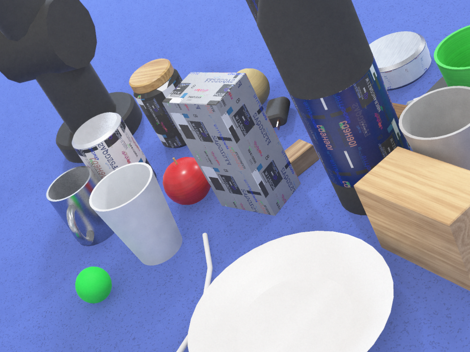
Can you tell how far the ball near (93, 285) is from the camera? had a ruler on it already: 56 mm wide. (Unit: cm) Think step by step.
Real span ≈ 5.6 cm (as stated)
Opposite edges: (75, 284), (111, 284)
Apparent span = 111 − 75 = 36 px
Focal length ≈ 790 px
Distance = focal length × real span ÷ apparent span = 790 × 5.6 ÷ 36 = 122.9 cm
